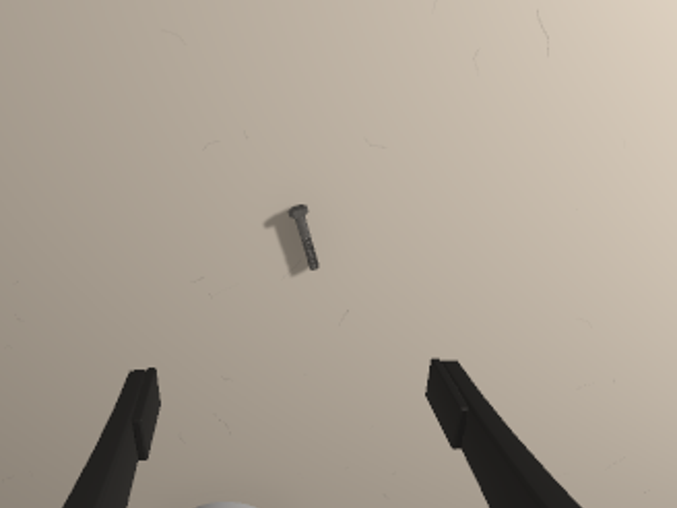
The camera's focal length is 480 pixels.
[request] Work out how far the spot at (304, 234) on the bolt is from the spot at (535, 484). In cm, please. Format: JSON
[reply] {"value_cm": 18.7}
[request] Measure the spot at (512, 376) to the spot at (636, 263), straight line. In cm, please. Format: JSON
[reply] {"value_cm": 9.9}
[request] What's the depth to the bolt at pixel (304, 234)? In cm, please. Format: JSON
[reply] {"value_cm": 26.6}
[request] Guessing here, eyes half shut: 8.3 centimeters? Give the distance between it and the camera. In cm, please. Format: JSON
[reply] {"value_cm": 26.6}
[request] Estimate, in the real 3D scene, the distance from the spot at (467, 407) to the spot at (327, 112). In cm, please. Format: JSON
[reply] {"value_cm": 17.3}
